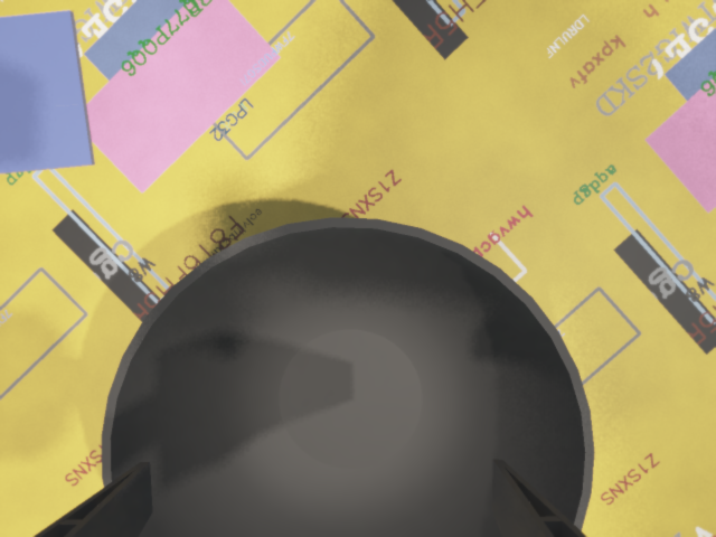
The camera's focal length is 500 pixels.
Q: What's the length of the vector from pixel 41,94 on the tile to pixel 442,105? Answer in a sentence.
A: My estimate is 16.6 centimeters.
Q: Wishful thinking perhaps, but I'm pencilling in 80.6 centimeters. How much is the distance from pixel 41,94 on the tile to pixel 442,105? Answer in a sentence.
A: My estimate is 16.6 centimeters.
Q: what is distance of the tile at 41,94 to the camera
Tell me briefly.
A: About 20.7 centimeters.
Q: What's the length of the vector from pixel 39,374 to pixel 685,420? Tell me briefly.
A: Straight line: 28.6 centimeters.
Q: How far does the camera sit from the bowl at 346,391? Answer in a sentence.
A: I'd estimate 21.7 centimeters.
